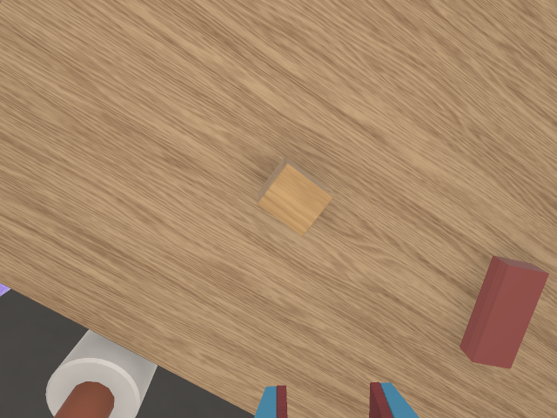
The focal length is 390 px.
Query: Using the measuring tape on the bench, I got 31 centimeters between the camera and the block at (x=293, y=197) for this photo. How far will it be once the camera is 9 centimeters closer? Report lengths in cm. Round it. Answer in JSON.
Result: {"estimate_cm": 22}
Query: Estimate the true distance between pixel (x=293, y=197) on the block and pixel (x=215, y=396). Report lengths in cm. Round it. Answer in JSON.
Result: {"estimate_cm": 69}
